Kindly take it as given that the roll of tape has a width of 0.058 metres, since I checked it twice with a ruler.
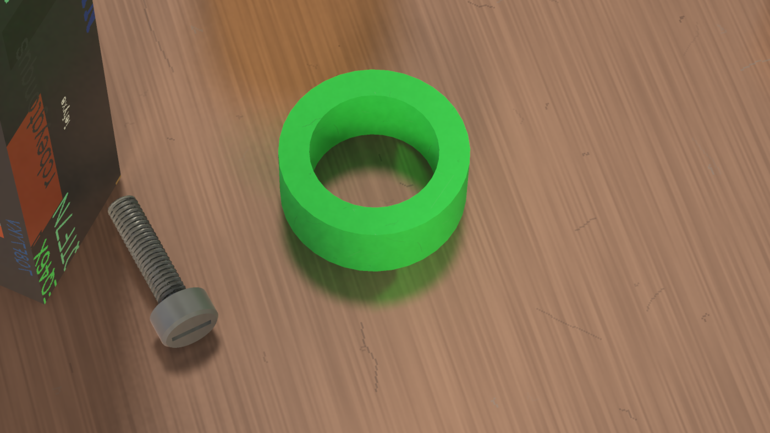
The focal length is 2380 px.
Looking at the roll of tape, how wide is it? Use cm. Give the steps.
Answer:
Real size = 5.8 cm (as stated)
There's nothing to calculate: the width is 5.8 cm.
